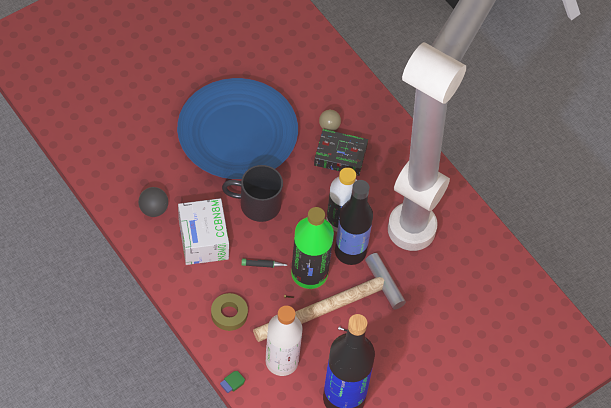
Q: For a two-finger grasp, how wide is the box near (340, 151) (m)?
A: 0.09
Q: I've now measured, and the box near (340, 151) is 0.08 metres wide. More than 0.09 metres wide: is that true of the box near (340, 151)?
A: No.
